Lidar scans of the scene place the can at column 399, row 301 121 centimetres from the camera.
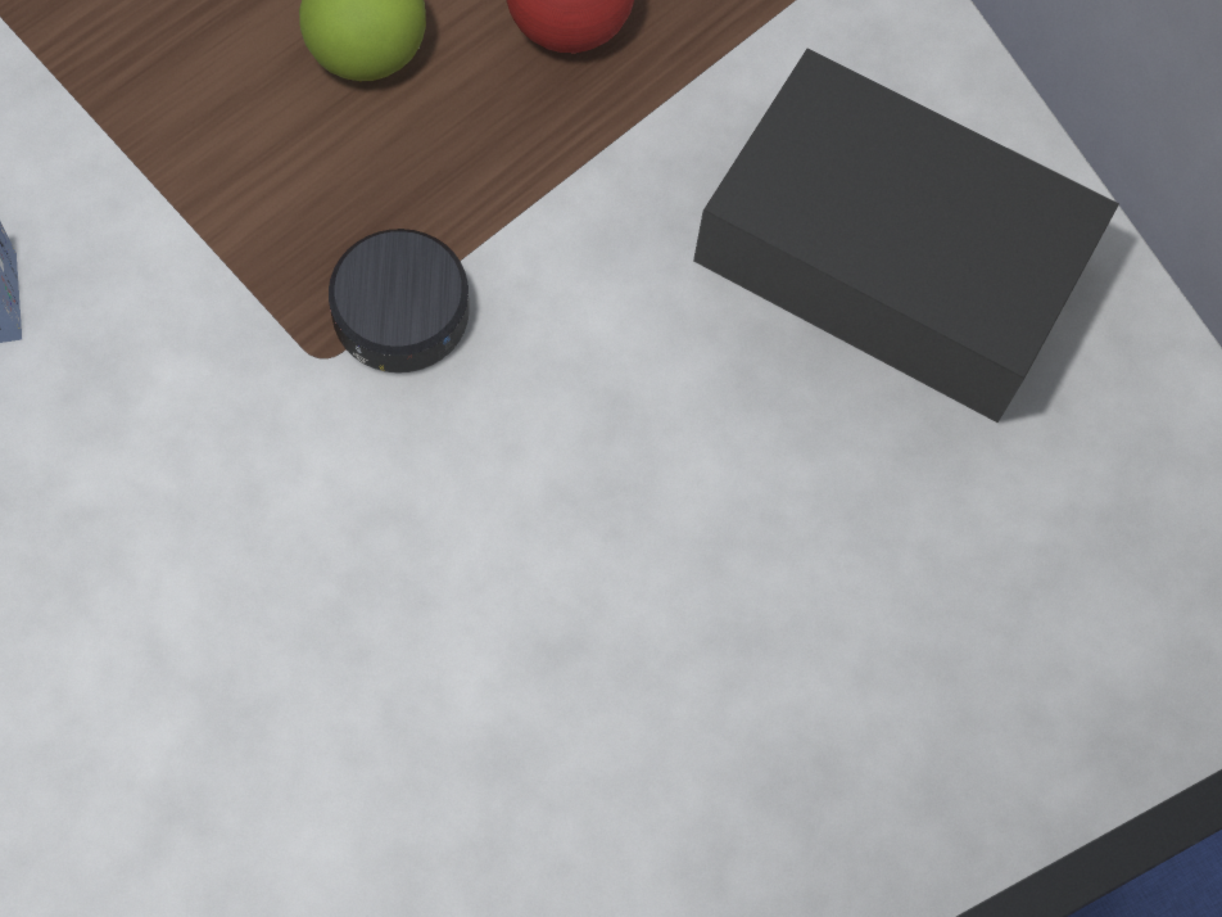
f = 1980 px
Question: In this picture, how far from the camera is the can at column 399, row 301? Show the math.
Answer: Depth: about 121.0 cm (your figure)
Answer: 121.0 cm
